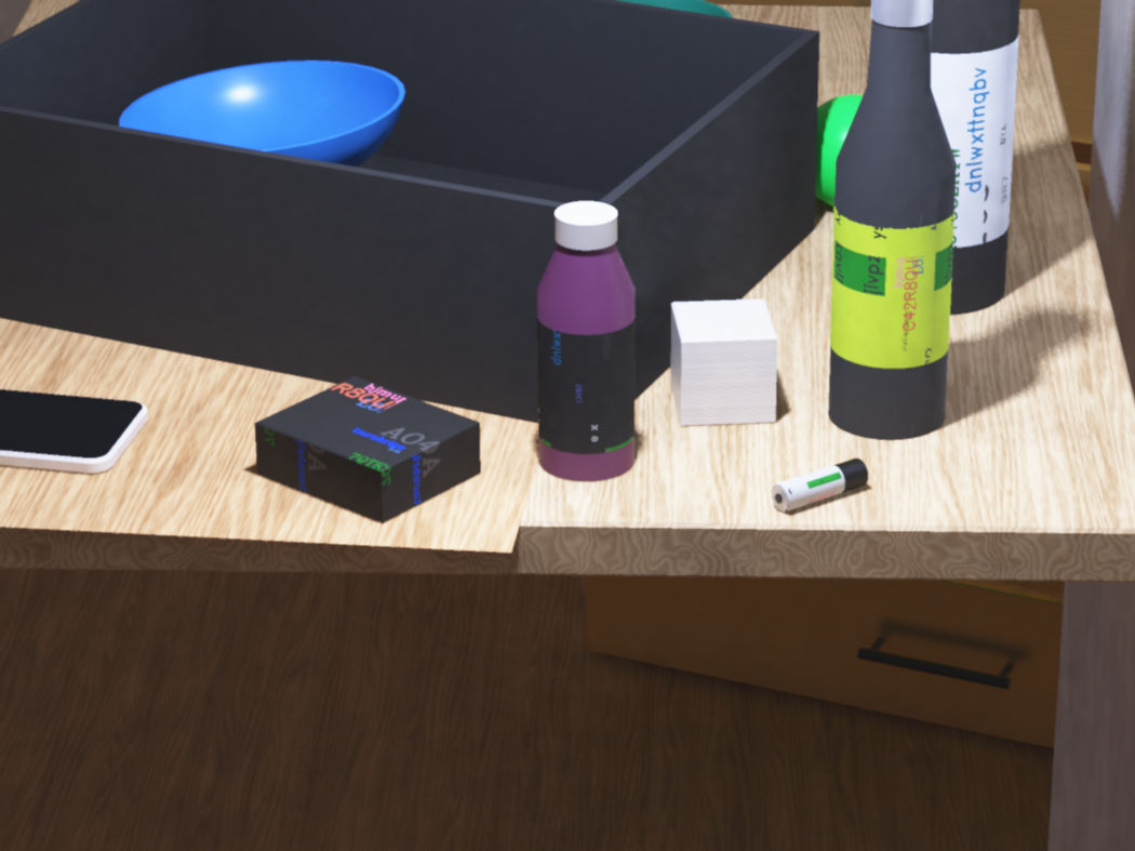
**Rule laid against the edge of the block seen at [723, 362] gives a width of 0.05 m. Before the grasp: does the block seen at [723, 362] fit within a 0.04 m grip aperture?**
no

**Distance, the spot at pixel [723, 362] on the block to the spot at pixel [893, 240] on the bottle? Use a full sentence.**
The distance from the spot at pixel [723, 362] on the block to the spot at pixel [893, 240] on the bottle is 0.11 m.

